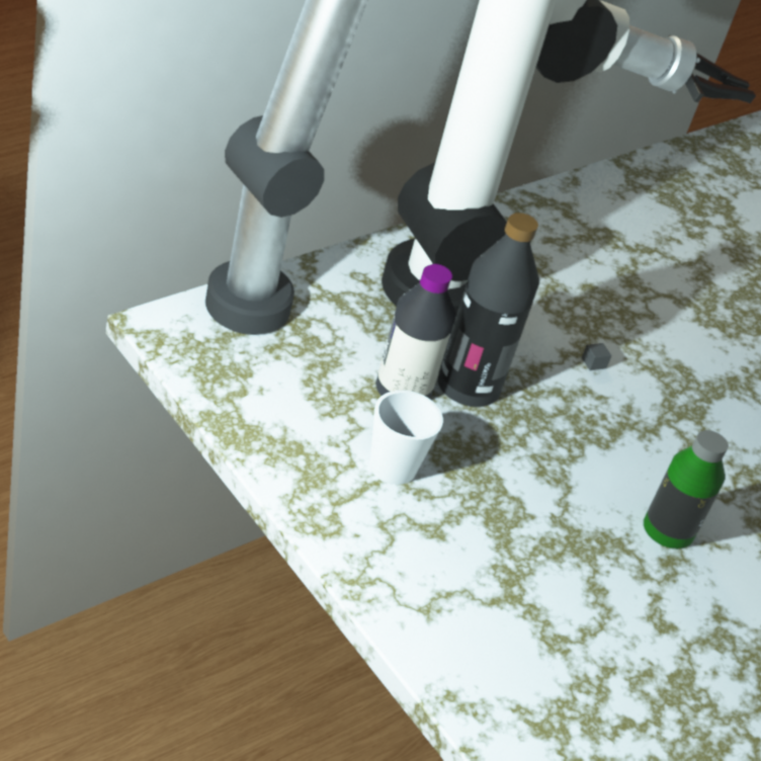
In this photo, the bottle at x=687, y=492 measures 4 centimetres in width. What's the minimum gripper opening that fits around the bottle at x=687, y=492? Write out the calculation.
True size ≈ 4.0 cm (as stated)
So the width is 4.0 cm.
